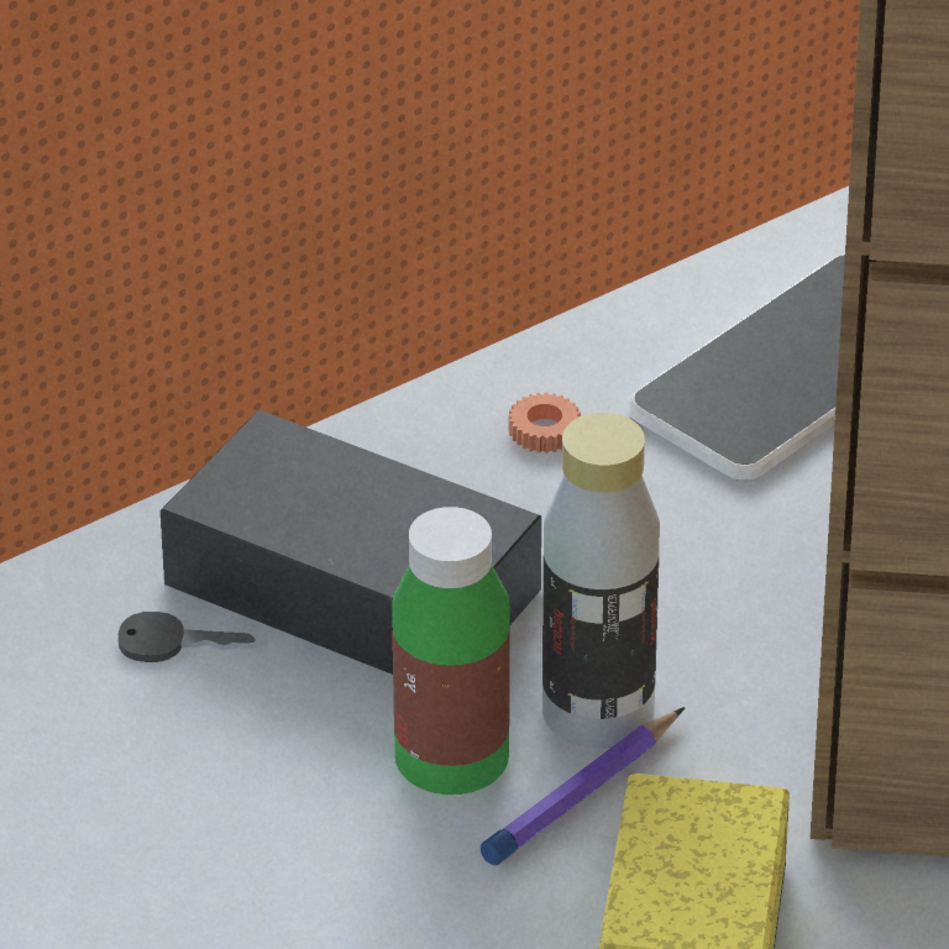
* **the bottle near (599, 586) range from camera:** 1.74 m
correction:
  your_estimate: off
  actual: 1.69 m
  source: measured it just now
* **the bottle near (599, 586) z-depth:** 1.69 m
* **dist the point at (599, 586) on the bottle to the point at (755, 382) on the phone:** 0.23 m
